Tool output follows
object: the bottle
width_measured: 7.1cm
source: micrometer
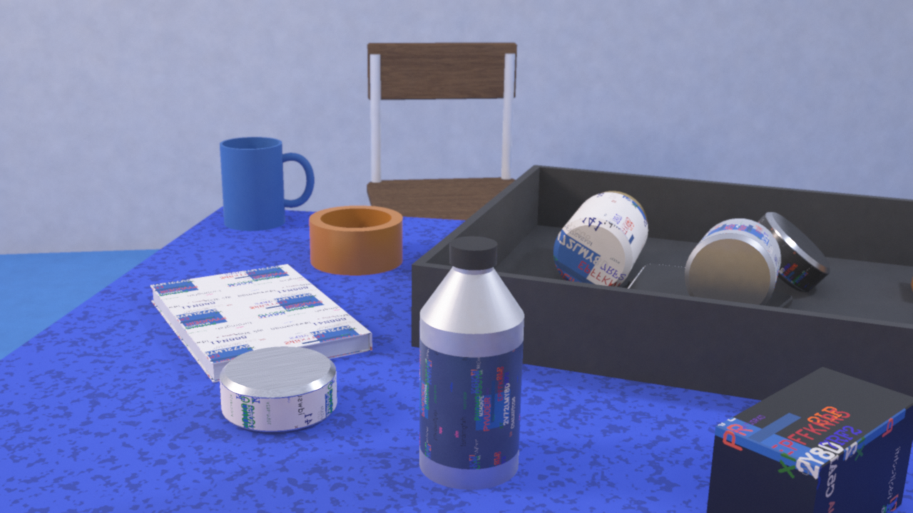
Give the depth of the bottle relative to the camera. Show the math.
Actual size = 7.1 cm, as given
Opposite edges: (419, 361), (521, 364)
Size in the image = √((521 - 419)² + (364 - 361)²) = 102 px
Focal length ≈ 1010 px
Distance = focal length × actual size / size in the image = 1010 × 7.1 / 102 = 70.3 cm
